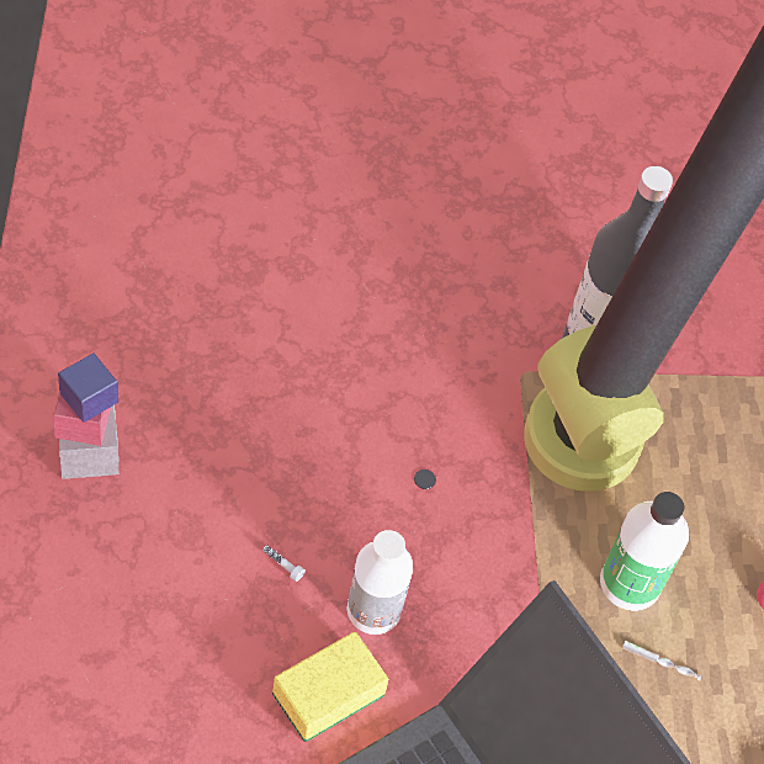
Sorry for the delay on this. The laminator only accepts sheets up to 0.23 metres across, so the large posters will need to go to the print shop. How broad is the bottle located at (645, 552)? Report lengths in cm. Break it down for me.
Distance from the camera ≈ 179.2 cm
Opposite edges: (617, 535), (675, 564)
Size in the image = √((675 − 617)² + (564 − 535)²) = 65 px
Focal length ≈ 1850 px
Actual size = distance from the camera × size in the image / focal length = 179.2 × 65 / 1850 = 6.3 cm
